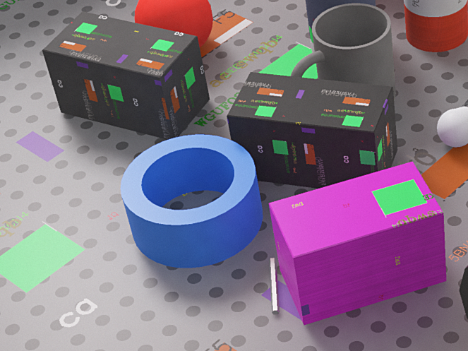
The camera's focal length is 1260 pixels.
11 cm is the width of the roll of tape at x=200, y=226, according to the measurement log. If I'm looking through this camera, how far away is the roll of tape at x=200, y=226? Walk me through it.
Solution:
True size ≈ 11.0 cm (your figure)
Edge pixels: (127, 215), (257, 187)
Size in the image = √((257 − 127)² + (215 − 187)²) = 133 px
Distance = focal length × true size ÷ size in the image = 1260 × 11.0 ÷ 133 = 104.2 cm
